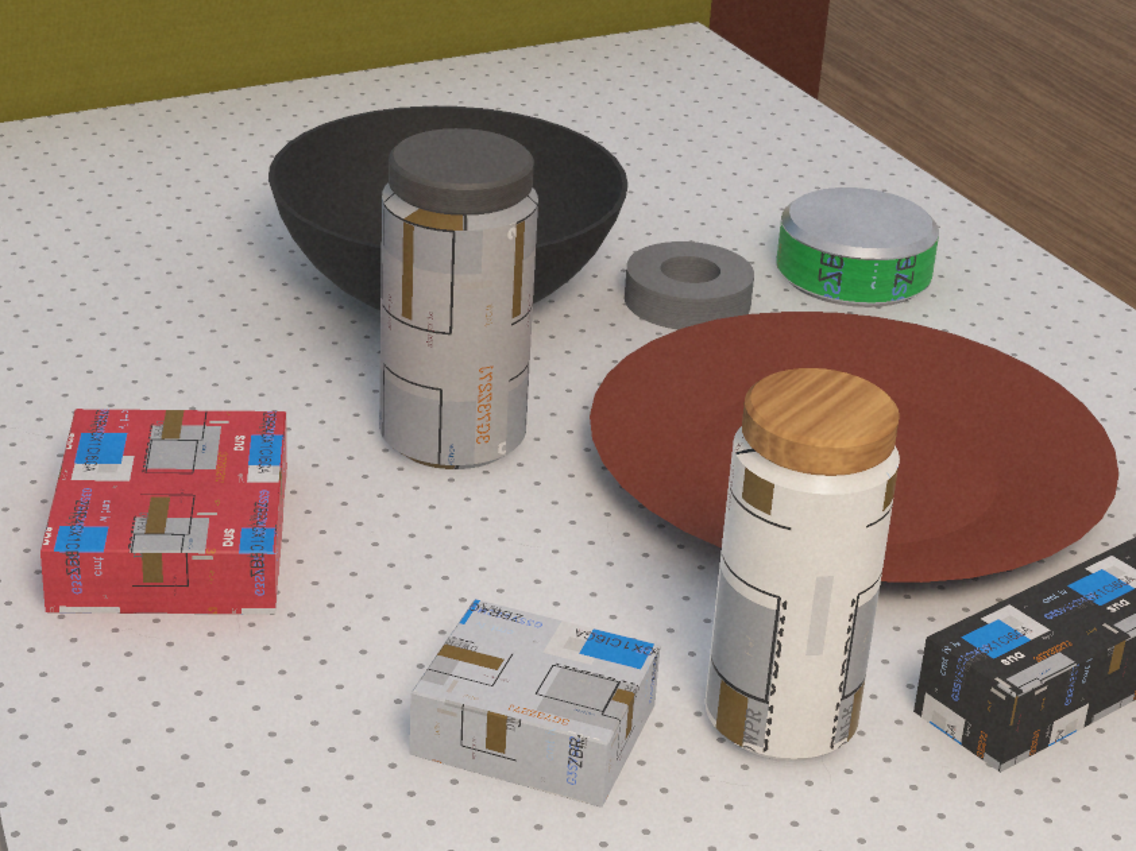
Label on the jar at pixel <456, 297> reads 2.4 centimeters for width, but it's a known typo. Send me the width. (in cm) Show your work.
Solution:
Depth ≈ 99.6 cm
Edge pixels: (380, 297), (531, 300)
Span in pixels = √((531 - 380)² + (300 - 297)²) = 151 px
Focal length ≈ 2200 px
Actual span = depth · span in pixels / focal length = 99.6 · 151 / 2200 = 6.8 cm
